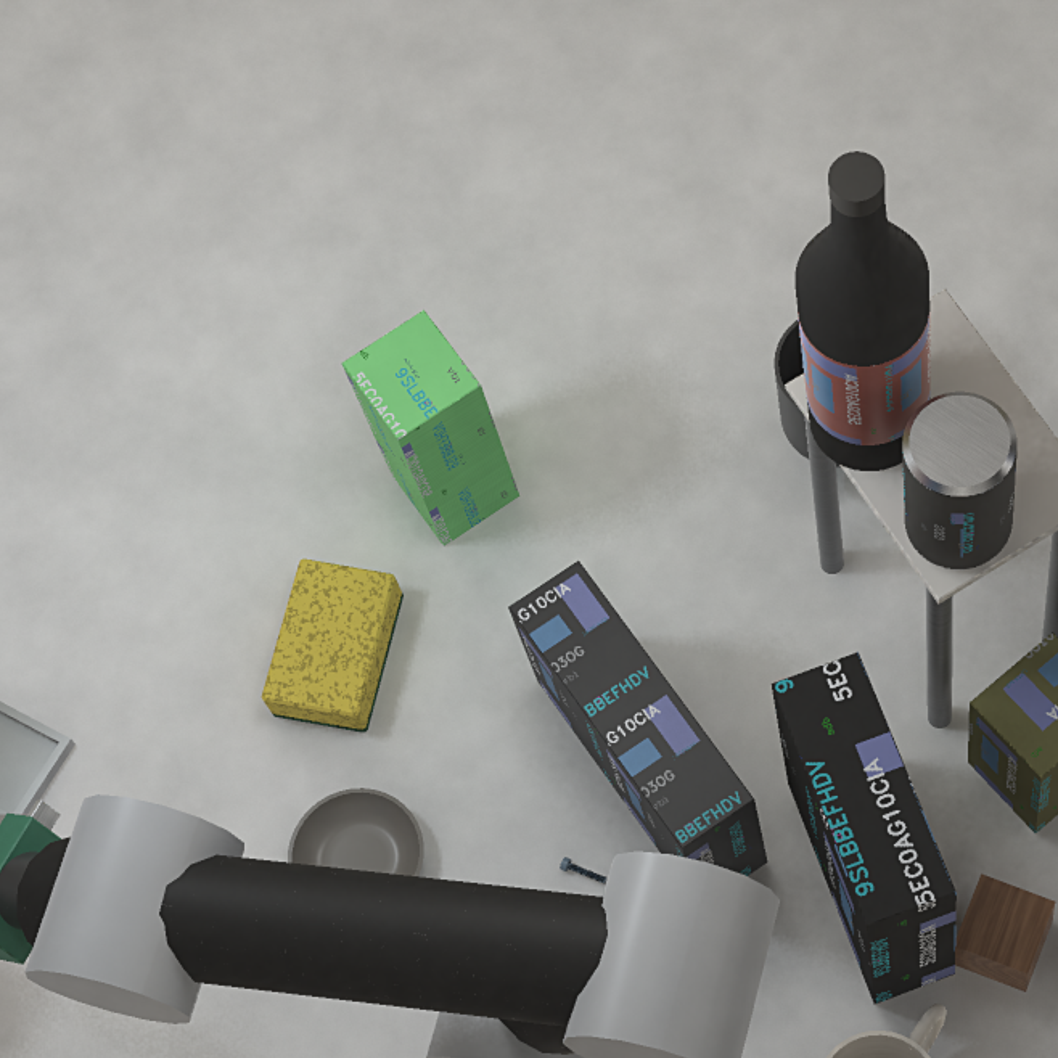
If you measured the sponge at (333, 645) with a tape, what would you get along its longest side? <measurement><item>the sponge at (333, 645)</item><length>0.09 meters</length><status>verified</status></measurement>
0.09 meters
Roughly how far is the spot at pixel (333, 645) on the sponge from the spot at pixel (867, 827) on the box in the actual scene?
0.36 meters
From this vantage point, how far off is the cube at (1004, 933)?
1.49 meters
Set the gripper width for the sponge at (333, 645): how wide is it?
0.06 meters
